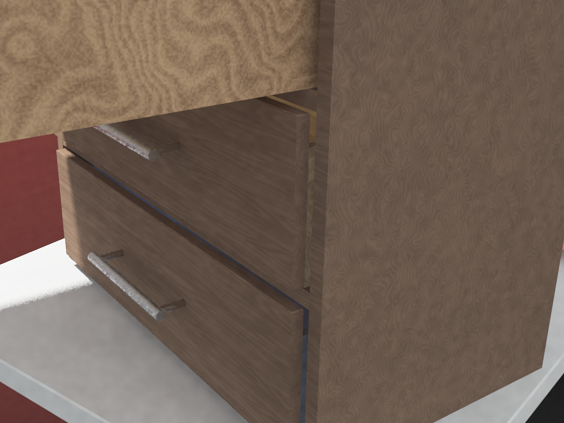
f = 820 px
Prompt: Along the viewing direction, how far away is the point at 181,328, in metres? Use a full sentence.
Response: The point at 181,328 sits 0.795 m from the camera.

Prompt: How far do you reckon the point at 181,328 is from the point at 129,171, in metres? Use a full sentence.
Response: Measured in 3D, the distance from the point at 181,328 to the point at 129,171 is 0.164 m.

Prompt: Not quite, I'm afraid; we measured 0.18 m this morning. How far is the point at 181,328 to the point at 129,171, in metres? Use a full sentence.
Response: Between the point at 181,328 and the point at 129,171, the distance is 0.18 m.

